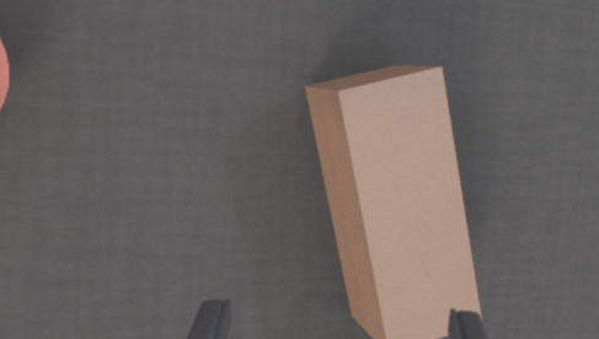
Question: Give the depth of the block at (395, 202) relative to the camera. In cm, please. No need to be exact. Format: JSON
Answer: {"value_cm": 22}

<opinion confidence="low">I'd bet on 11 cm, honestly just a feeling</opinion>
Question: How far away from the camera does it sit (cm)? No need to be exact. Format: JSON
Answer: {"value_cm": 22}

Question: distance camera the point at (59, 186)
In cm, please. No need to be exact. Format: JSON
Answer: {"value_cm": 22}

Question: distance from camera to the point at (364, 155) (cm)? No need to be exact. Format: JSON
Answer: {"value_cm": 21}

